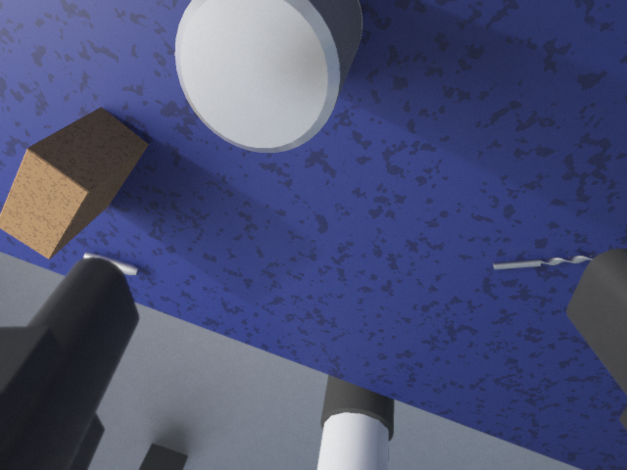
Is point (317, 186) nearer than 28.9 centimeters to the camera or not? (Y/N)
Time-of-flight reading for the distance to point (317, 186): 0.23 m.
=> Y.
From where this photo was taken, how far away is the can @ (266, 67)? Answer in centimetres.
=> 10.8 centimeters.
